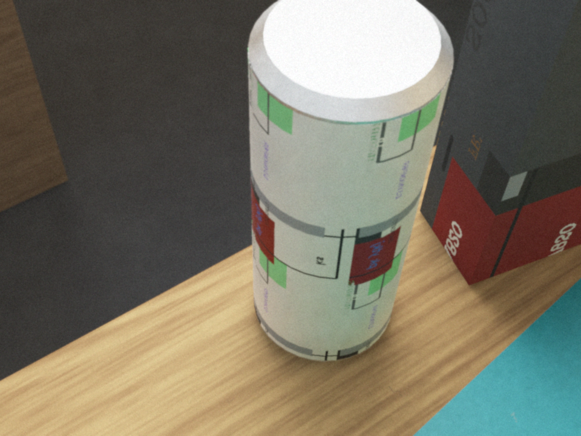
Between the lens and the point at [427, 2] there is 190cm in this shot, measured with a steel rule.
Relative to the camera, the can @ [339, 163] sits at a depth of 21cm.
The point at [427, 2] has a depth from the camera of 190cm.
